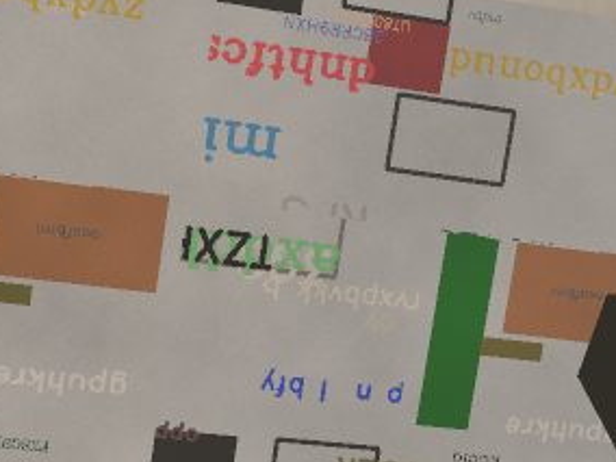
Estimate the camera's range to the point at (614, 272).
9.5 inches

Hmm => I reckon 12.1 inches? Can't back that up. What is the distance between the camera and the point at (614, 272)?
9.5 inches

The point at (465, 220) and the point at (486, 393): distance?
1.8 inches

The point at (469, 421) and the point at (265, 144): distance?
3.6 inches

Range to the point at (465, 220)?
8.9 inches

